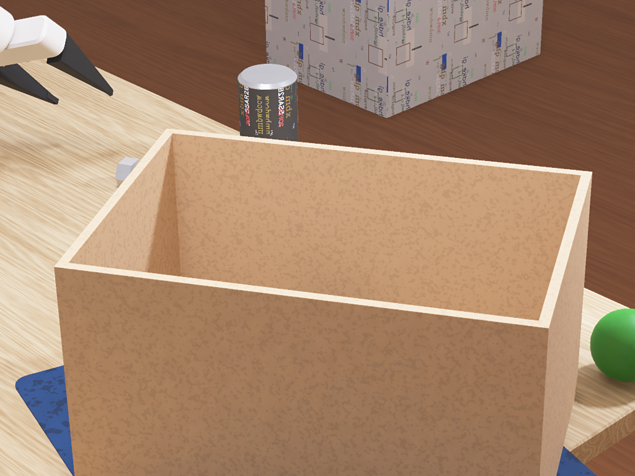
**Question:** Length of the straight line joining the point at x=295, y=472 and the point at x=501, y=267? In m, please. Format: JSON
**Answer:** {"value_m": 0.29}

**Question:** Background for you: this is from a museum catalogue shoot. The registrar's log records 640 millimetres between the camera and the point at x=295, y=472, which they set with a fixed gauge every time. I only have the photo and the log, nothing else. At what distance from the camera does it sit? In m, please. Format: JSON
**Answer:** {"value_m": 0.64}

